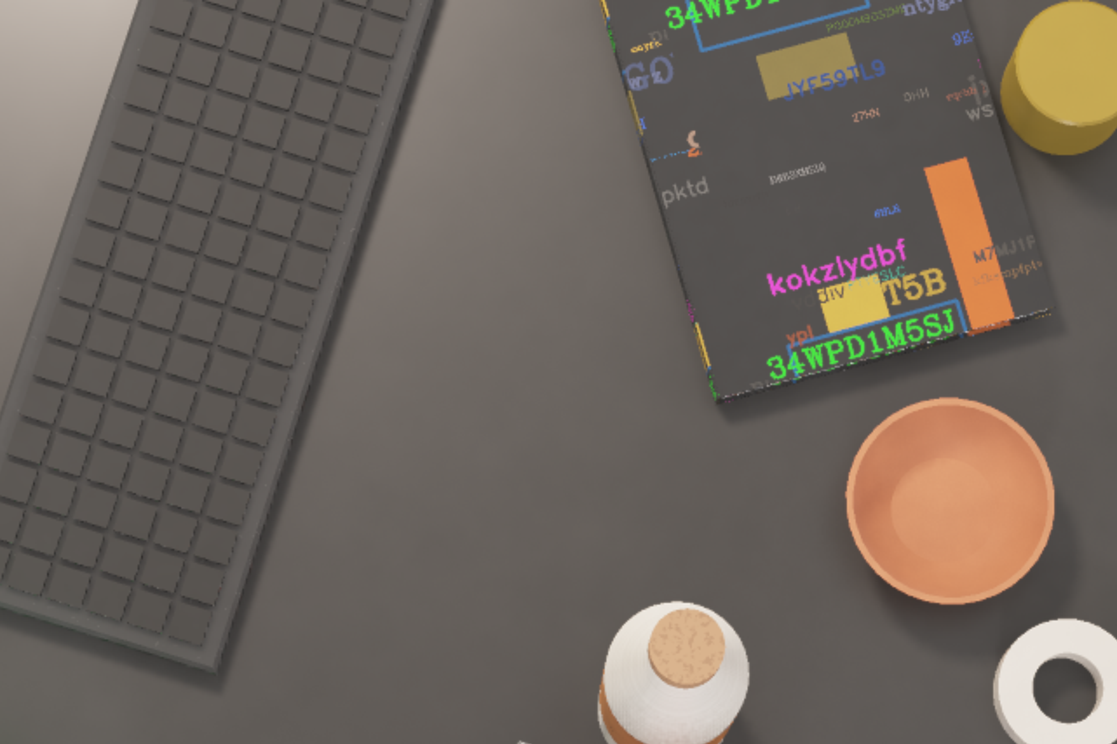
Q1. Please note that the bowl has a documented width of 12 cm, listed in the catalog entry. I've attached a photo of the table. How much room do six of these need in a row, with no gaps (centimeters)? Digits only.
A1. 72

